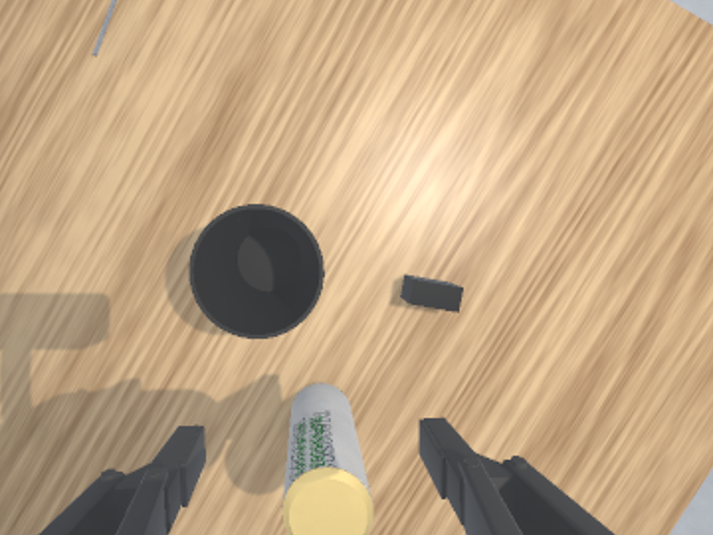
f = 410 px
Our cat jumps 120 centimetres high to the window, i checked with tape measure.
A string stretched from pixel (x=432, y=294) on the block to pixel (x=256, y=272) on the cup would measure 15 centimetres.
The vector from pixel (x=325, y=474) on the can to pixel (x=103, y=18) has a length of 40 centimetres.
